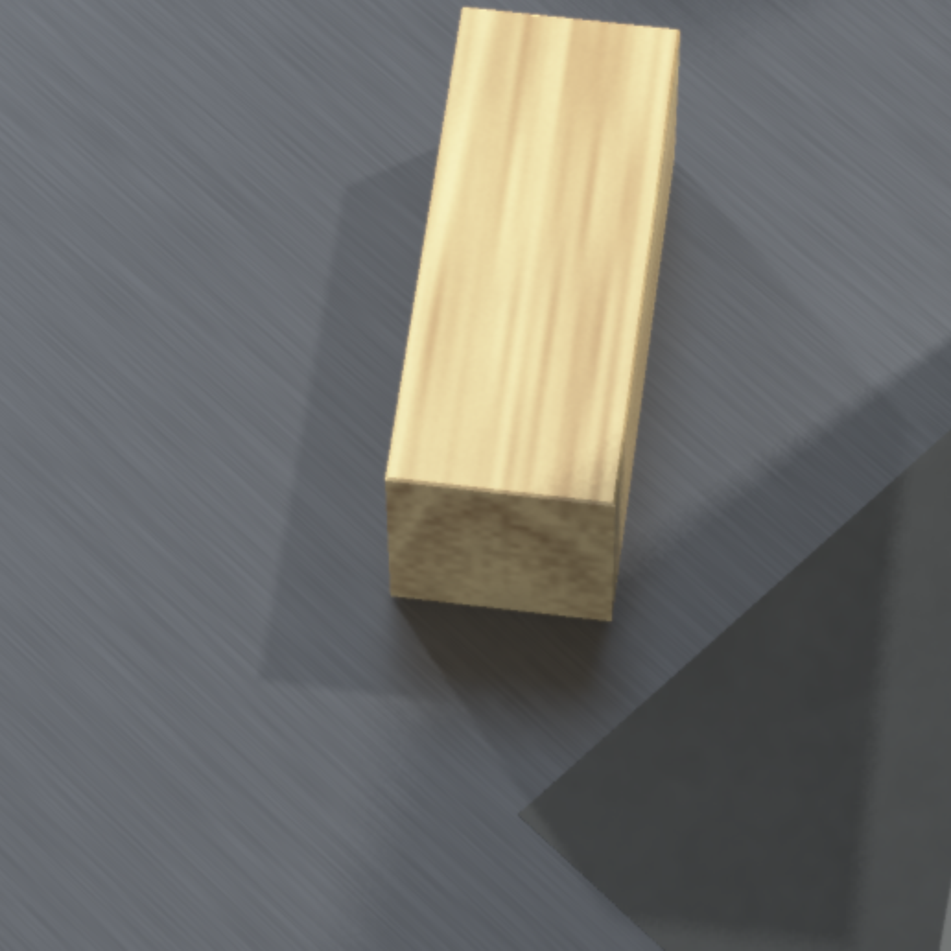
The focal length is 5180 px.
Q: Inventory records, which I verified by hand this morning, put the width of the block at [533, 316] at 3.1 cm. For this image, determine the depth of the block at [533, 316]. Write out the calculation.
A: Physical size = 3.1 cm (as stated)
Endpoints: (415, 296), (649, 328)
Size in the image = sqrt((649 - 415)**2 + (328 - 296)**2) = 236 px
Distance from the camera = focal length * physical size / size in the image = 5180 * 3.1 / 236 = 68.0 cm
